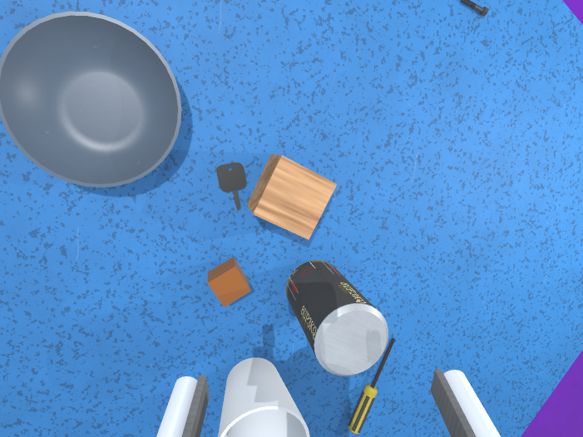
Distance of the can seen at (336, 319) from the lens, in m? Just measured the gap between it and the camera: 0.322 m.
0.322
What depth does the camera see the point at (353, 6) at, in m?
0.408
